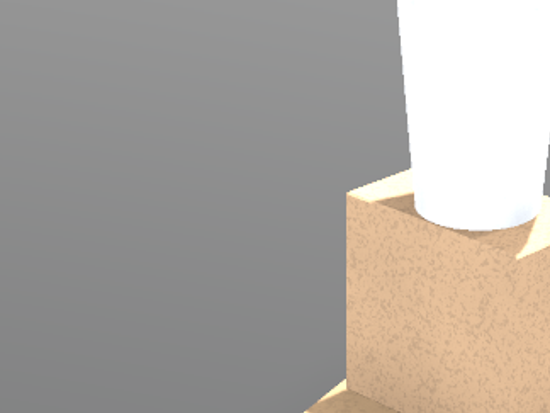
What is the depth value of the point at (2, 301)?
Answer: Looks like 1052 mm.
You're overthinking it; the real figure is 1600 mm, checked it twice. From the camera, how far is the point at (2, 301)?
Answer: The camera is 1600 mm from the point at (2, 301).
